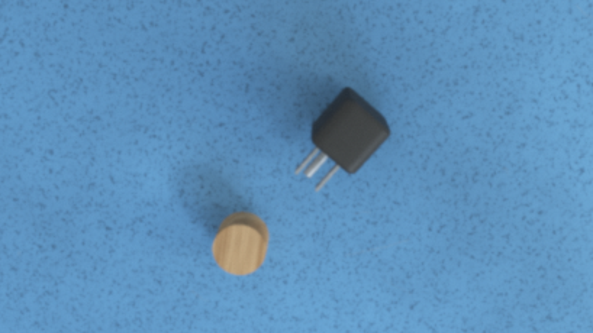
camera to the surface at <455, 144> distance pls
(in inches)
15.2 inches.
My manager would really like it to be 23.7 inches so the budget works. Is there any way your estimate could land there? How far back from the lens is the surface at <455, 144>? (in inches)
Looks like 15.2 inches.
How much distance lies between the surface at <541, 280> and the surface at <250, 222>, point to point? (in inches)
Roughly 6.1 inches in a straight line.
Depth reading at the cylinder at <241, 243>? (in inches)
The cylinder at <241, 243> sits about 15 inches away.
